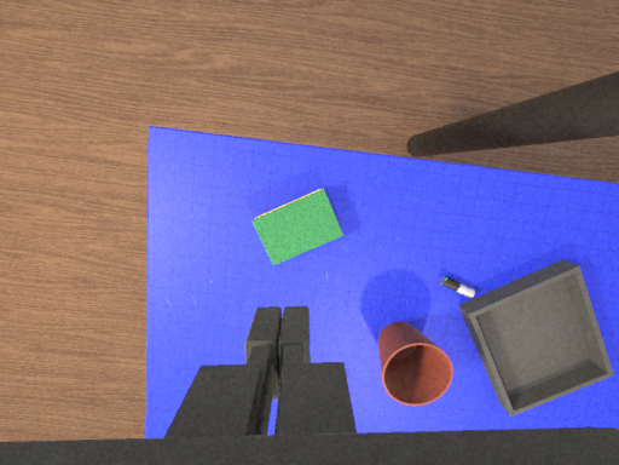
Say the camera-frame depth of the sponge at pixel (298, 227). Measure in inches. 15.8 inches.
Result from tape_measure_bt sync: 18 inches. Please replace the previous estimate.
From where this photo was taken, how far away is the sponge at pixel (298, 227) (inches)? 18 inches.
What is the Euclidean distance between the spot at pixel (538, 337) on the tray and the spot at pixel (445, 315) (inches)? 6.7 inches.
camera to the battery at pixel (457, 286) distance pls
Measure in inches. 19.5 inches.
